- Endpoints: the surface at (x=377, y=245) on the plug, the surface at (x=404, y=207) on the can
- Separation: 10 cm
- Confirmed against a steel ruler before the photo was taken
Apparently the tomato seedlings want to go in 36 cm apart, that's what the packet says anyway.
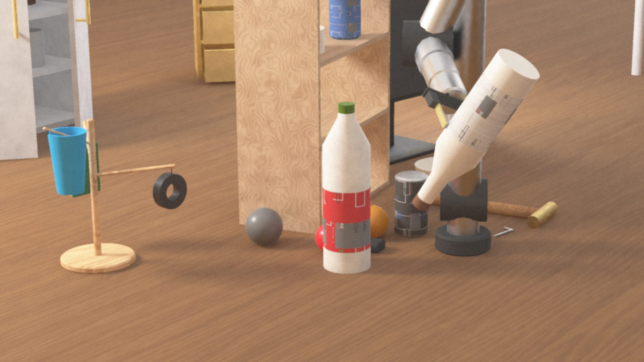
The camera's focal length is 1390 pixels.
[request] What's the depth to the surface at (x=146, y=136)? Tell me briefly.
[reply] Depth: 295 cm.
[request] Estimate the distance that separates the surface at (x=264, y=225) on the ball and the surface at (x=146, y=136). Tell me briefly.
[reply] I get 79 cm.
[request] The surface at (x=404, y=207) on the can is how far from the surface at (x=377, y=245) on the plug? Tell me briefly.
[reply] It comes to 10 cm.
